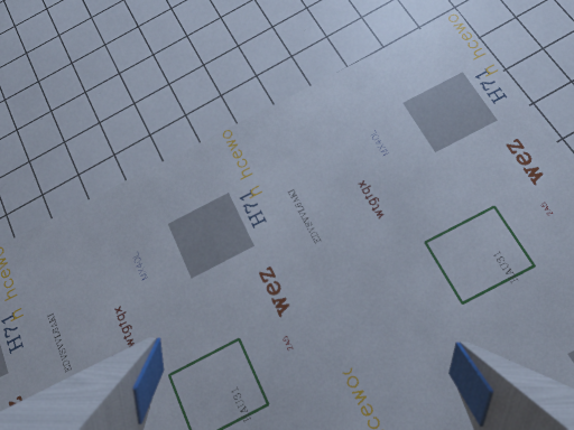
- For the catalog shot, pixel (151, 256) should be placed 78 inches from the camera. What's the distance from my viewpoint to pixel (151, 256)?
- roughly 7 inches
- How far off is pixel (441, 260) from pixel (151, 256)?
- roughly 5 inches
